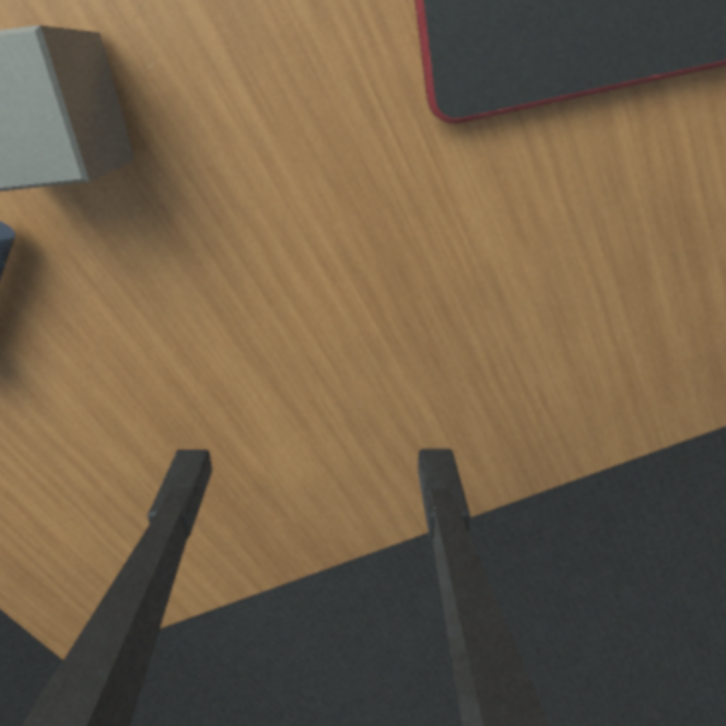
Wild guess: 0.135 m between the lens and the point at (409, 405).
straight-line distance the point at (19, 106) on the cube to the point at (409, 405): 0.186 m
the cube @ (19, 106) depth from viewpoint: 0.139 m
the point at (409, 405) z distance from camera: 0.249 m
